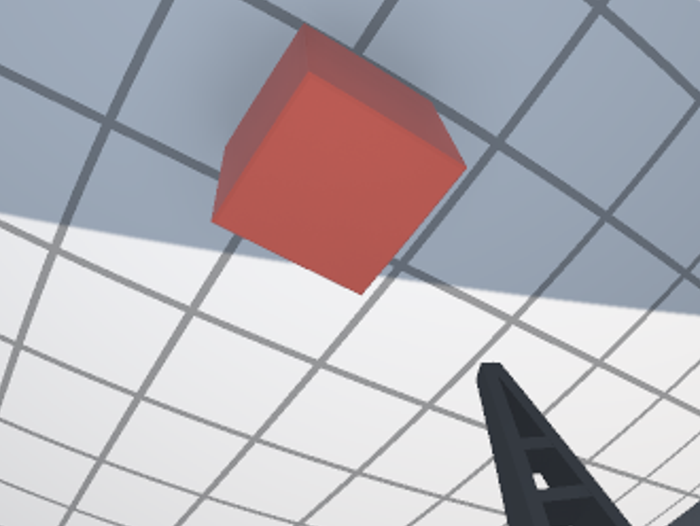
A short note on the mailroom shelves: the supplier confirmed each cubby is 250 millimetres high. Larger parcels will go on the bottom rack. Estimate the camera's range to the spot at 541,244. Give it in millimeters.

243 millimetres

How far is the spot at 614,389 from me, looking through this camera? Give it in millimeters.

301 millimetres

